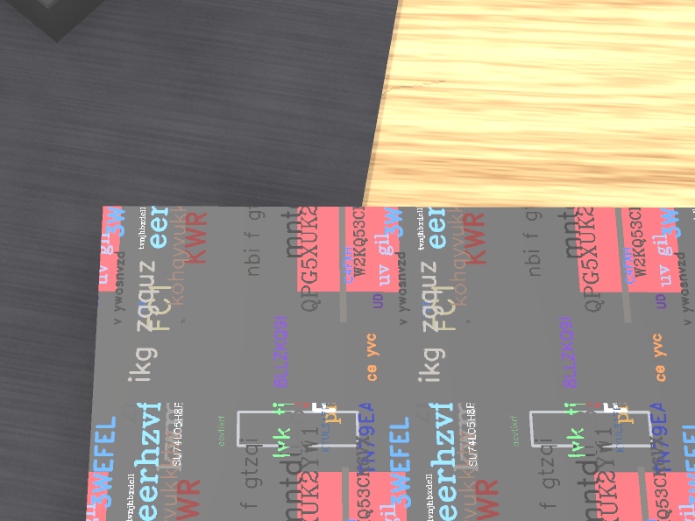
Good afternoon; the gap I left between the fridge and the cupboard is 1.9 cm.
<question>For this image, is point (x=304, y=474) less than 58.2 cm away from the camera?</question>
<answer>yes</answer>
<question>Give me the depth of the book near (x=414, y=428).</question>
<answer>46.2 cm</answer>
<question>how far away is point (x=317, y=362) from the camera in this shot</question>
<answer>47 cm</answer>
